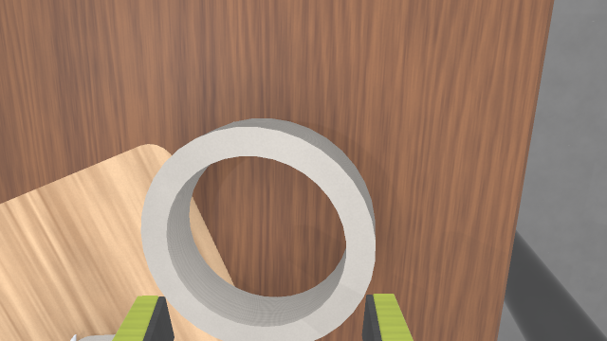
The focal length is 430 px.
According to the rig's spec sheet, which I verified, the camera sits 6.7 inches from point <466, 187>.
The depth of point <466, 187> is 6.7 inches.
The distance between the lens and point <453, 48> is 6.2 inches.
